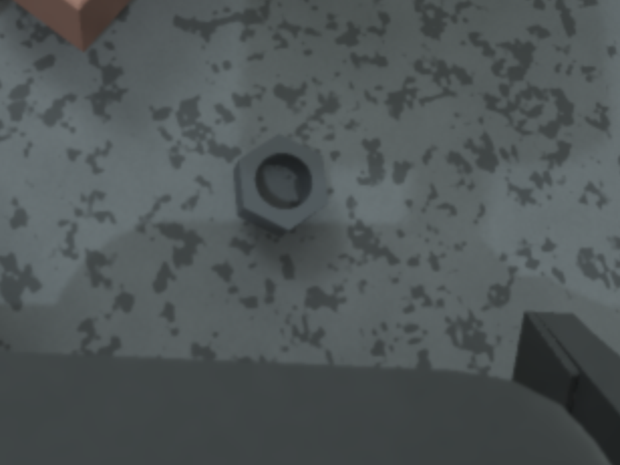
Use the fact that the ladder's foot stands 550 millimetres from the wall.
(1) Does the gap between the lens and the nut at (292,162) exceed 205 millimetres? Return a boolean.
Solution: False
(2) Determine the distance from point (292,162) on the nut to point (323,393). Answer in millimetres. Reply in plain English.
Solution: Taking depth into account, point (292,162) on the nut and point (323,393) are 79 millimetres apart.
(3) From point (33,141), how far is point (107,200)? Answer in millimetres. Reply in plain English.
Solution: A straight line from point (33,141) to point (107,200) would be 19 millimetres long.
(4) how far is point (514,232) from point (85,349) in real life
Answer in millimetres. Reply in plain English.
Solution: From point (85,349) to point (514,232) it is 87 millimetres.
